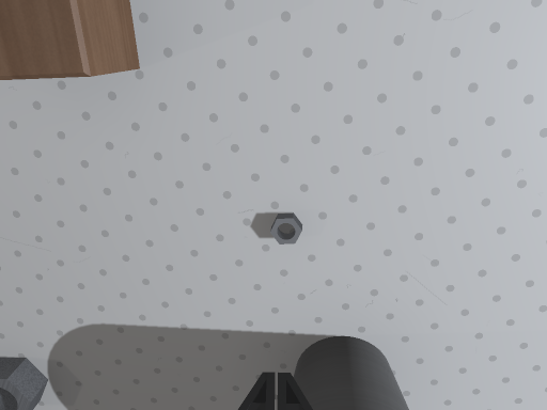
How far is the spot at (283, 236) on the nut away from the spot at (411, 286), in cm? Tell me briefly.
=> Somewhere around 6.8 cm.
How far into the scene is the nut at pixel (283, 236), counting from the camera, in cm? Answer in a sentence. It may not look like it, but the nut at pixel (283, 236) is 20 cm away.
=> I'll go with the given 20 cm.
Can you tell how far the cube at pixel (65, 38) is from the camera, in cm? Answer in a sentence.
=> The depth is 13.6 cm.
